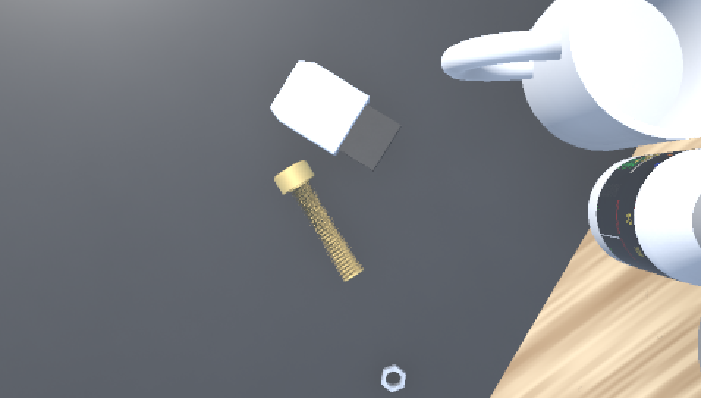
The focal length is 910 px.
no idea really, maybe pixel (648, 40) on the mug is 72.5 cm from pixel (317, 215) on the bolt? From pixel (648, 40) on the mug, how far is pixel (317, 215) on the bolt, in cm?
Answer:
About 15.3 cm.
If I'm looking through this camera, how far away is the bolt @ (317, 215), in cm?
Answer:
37.2 cm from the camera.
